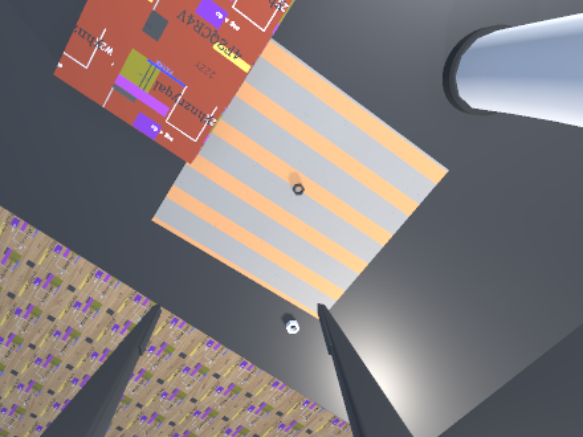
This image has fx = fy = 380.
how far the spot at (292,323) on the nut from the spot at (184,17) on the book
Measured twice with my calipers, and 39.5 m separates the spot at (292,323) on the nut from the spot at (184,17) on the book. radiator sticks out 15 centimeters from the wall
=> Roughly 39.5 centimeters. The 39.5 m figure must have the wrong number or unit.
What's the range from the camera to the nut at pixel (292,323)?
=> About 53.3 centimeters.
